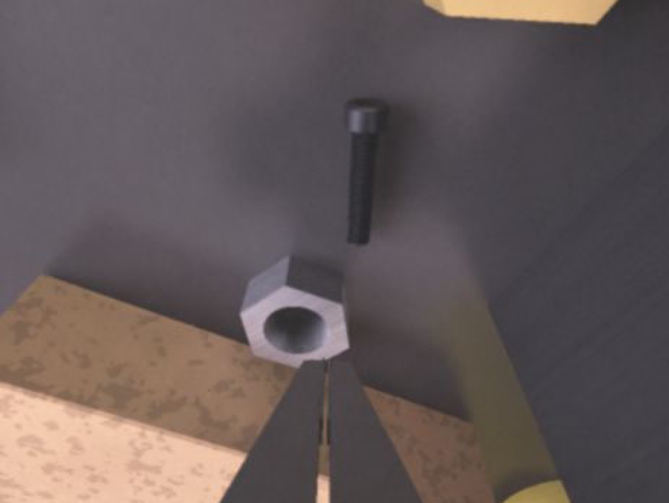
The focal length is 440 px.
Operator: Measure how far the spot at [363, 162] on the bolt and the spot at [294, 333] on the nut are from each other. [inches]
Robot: 2.1
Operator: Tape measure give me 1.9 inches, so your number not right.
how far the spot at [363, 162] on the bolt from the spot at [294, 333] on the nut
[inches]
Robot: 1.9
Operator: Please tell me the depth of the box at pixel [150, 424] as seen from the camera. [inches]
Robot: 3.5
